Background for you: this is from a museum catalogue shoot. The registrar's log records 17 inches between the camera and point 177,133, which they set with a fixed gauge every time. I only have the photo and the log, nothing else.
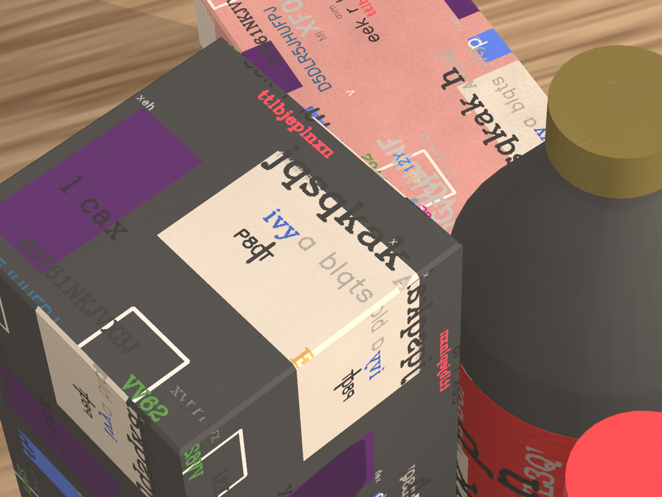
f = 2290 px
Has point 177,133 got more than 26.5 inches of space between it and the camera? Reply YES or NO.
NO
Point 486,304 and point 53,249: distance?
Roughly 4.2 inches
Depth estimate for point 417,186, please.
Roughly 22.6 inches
